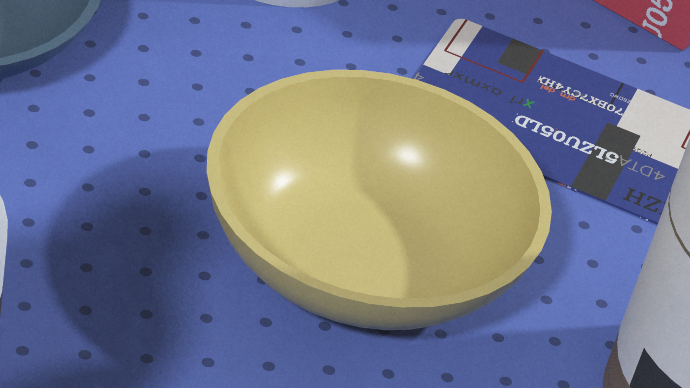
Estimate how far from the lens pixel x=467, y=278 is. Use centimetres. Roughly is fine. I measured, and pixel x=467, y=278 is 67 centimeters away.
67 centimeters
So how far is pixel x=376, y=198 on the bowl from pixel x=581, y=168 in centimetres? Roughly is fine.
8 centimeters
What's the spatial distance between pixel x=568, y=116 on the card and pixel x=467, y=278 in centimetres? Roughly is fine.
10 centimeters
